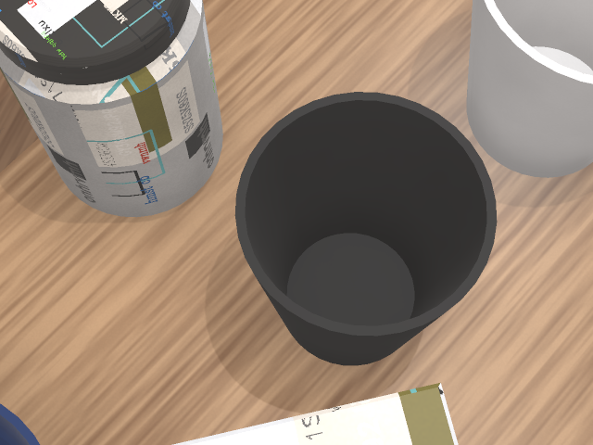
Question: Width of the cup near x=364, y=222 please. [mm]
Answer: 80 mm, roughly.

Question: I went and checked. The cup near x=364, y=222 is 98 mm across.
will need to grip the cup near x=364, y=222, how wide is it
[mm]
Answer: 98 mm wide.

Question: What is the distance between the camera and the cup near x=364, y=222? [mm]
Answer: That's 480 mm.

